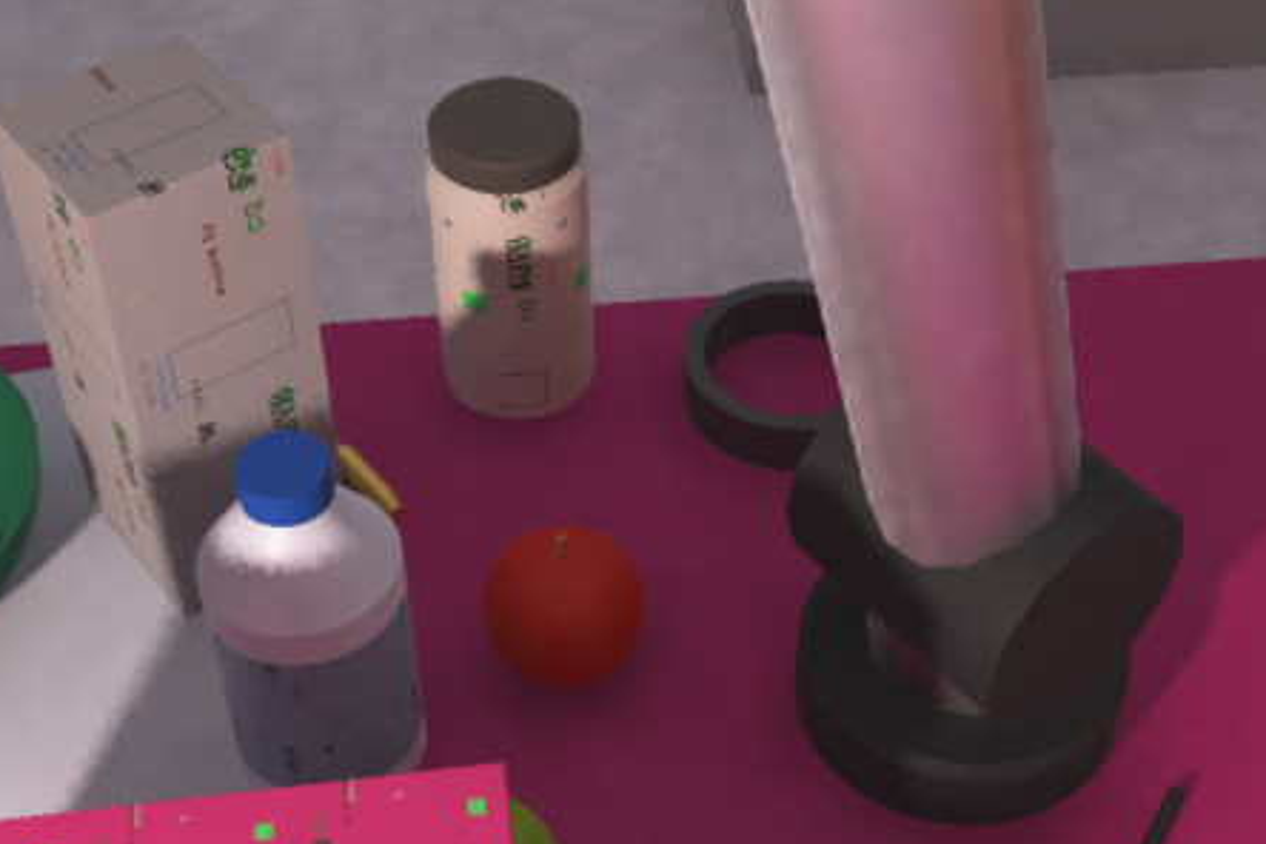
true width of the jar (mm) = 60
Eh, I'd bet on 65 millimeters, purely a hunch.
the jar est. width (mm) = 60
